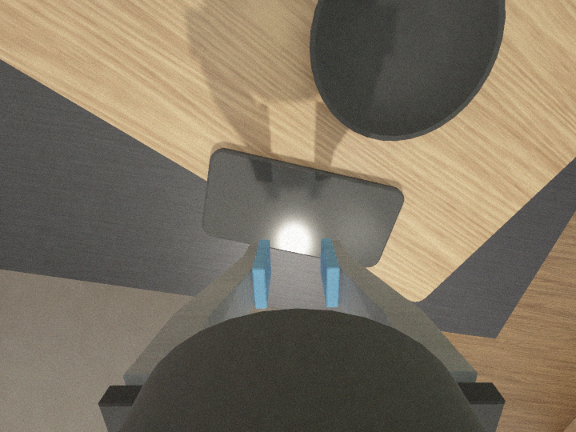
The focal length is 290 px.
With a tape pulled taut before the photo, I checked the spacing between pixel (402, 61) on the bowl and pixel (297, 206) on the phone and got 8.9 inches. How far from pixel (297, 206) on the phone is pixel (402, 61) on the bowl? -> 8.9 inches
